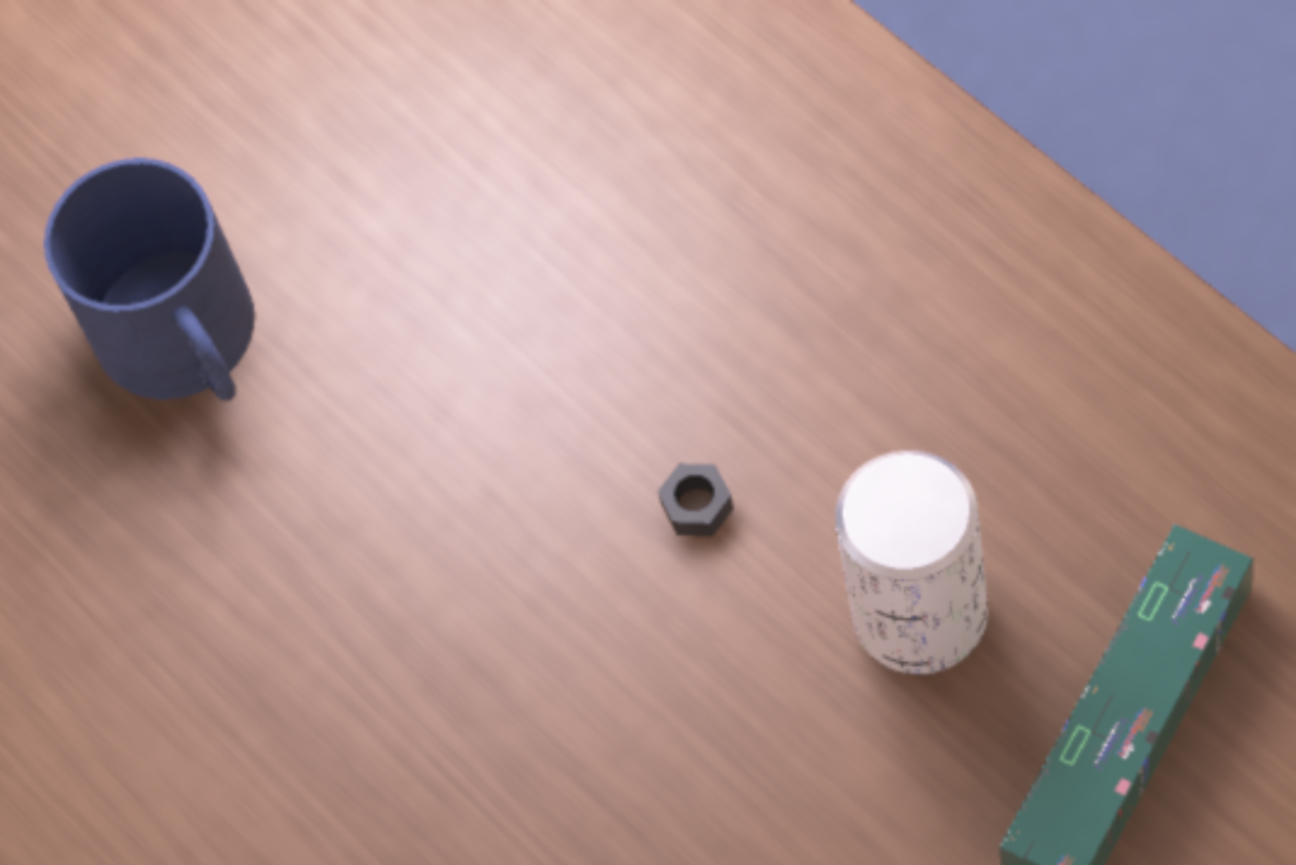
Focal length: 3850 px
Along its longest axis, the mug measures 0.13 metres.
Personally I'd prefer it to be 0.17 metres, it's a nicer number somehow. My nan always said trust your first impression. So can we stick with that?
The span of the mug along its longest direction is 0.13 metres.
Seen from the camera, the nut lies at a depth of 1.93 metres.
